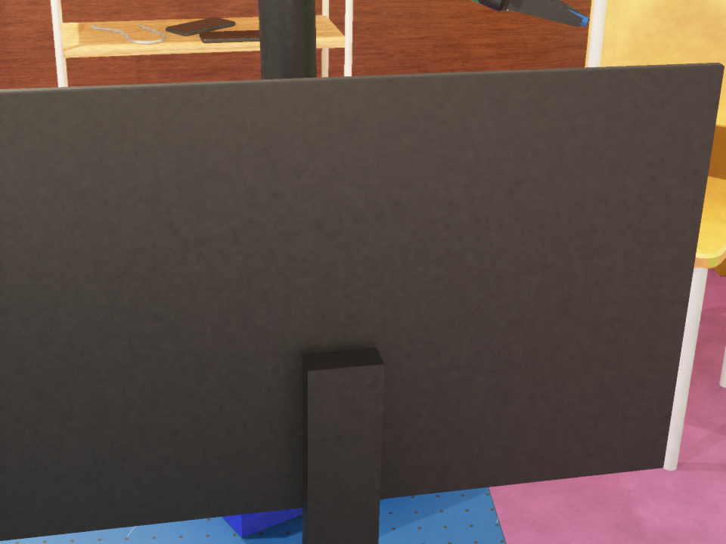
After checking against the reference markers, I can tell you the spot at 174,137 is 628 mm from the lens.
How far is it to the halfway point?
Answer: That would be 314 mm.
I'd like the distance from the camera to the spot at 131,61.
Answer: 3057 mm.
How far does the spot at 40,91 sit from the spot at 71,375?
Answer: I get 166 mm.
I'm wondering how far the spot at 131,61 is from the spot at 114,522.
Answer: Straight line: 2478 mm.
